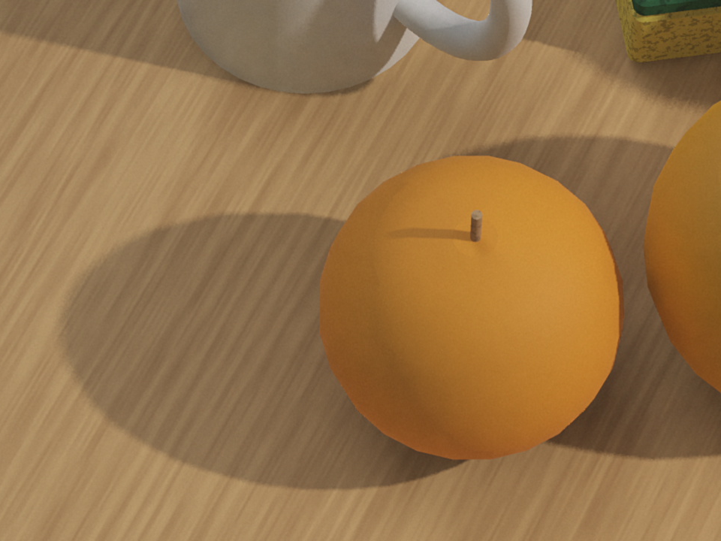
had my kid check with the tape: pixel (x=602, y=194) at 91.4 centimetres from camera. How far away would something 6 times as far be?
548.4 centimetres
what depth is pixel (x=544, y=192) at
84.5 centimetres
